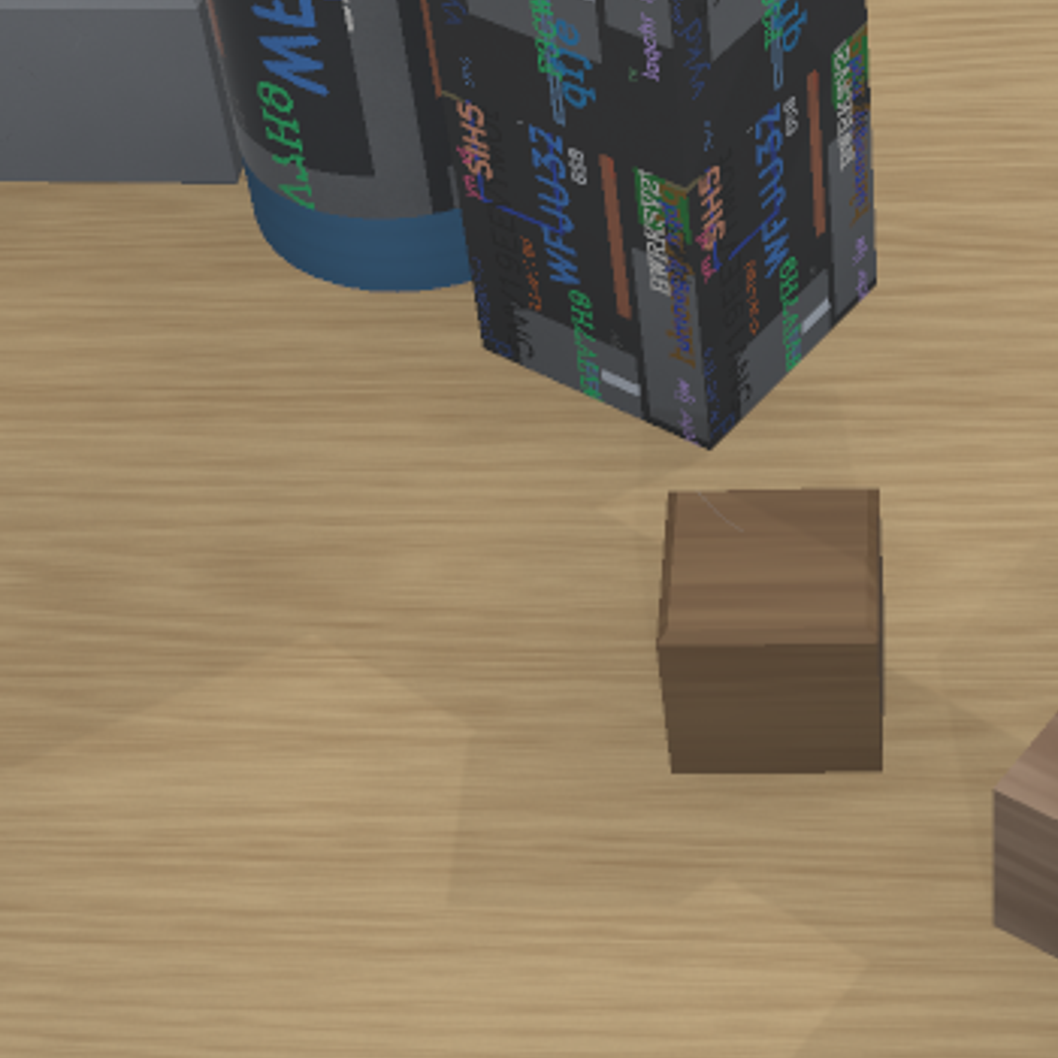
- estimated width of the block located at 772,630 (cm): 2.9
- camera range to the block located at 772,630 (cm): 39.7
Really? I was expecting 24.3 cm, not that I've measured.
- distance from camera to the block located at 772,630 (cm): 39.7
